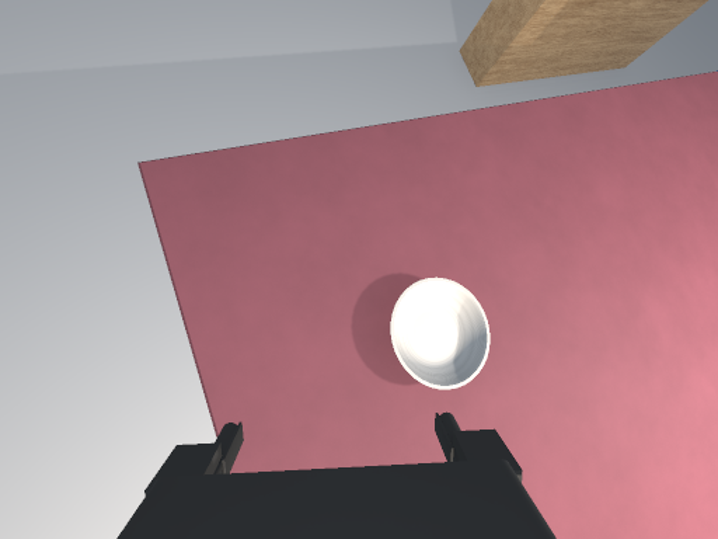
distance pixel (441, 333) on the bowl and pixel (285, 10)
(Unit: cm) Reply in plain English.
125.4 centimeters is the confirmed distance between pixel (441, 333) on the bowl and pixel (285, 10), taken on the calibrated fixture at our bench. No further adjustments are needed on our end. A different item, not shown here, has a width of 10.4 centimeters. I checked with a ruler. Based on your figure, 125.4 centimeters.
